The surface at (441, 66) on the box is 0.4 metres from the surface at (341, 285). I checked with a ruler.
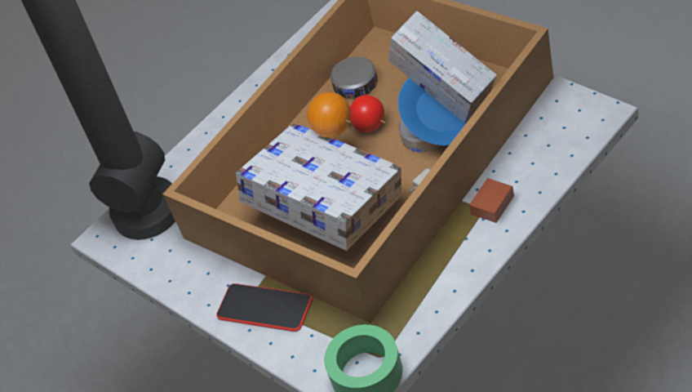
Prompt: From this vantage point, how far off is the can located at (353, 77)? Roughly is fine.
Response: 2.3 metres

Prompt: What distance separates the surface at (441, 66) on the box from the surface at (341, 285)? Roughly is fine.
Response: 0.4 metres

